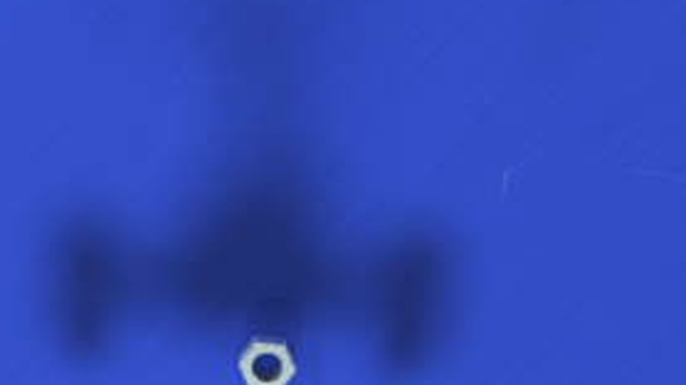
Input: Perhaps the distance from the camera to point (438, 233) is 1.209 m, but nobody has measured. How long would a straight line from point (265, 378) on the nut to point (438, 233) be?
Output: 0.044 m
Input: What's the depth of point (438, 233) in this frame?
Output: 0.205 m
